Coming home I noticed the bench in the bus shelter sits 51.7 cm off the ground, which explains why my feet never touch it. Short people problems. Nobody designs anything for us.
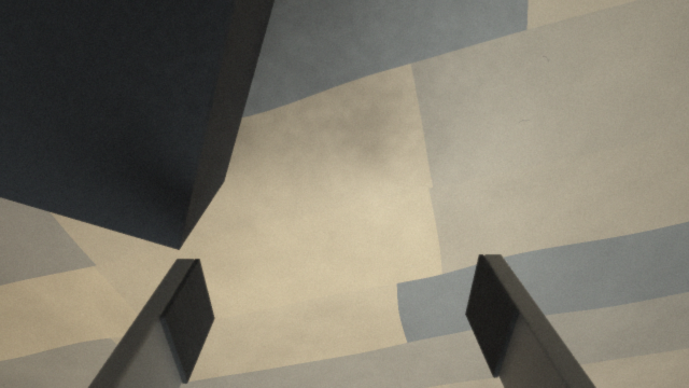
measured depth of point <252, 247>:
18.2 cm
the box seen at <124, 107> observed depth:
8.9 cm
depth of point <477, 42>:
13.1 cm
